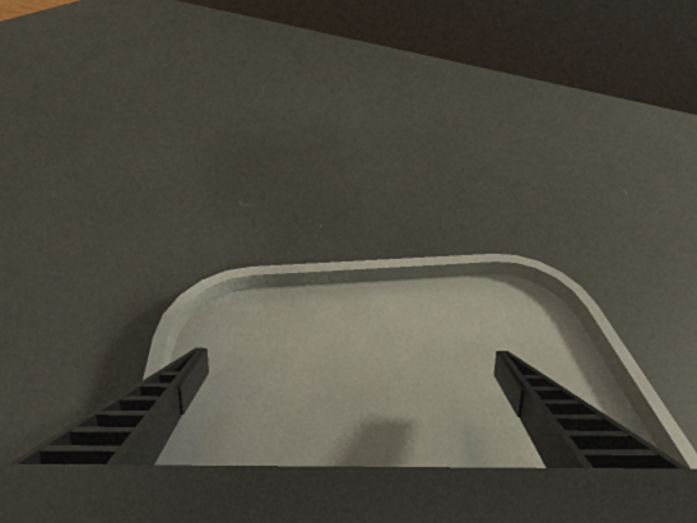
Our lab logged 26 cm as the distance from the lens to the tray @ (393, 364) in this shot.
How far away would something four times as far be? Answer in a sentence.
That would be 104 cm.
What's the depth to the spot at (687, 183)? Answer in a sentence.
It's 41.9 cm away.
